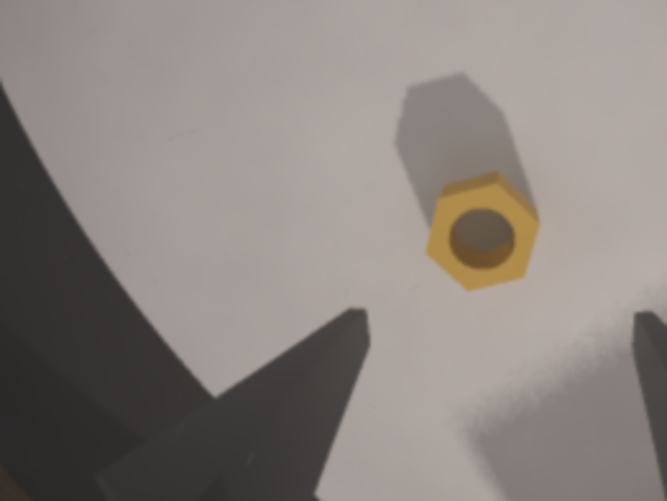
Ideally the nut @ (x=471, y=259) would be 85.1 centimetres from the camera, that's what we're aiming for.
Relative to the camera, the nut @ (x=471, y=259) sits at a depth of 21.4 centimetres.
